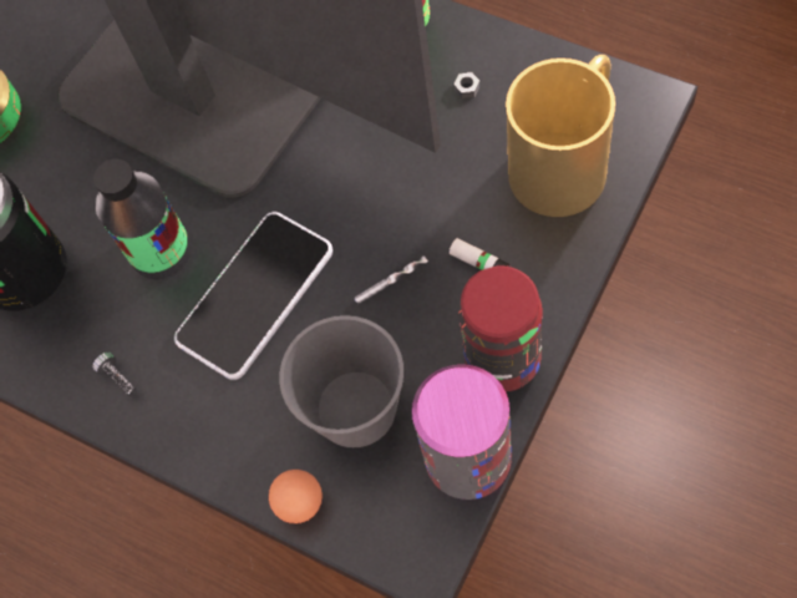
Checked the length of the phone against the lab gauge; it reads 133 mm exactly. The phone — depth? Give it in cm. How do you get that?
True size = 13.3 cm, as given
Edge pixels: (203, 362), (302, 227)
Apparent size = sqrt((302 - 203)^2 + (362 - 227)^2) = 167 px
Focal length ≈ 1180 px
Distance from the camera = focal length * true size / apparent size = 1180 * 13.3 / 167 = 94.0 cm
